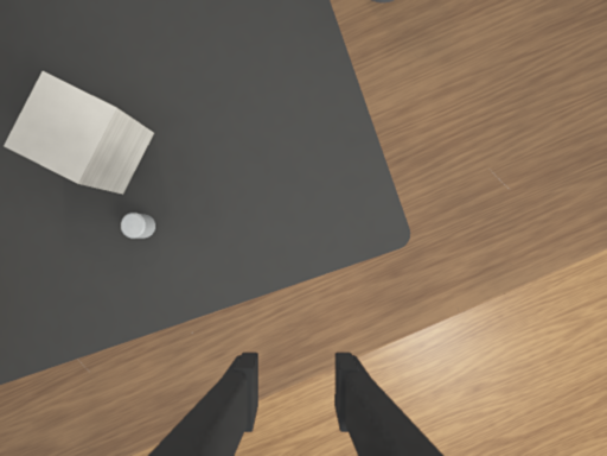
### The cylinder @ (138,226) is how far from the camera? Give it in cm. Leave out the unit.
28.8

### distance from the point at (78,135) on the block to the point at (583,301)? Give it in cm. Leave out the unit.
140.1

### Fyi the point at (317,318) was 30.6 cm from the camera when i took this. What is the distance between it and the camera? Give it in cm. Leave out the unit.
30.6

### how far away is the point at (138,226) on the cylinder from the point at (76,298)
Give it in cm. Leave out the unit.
9.2

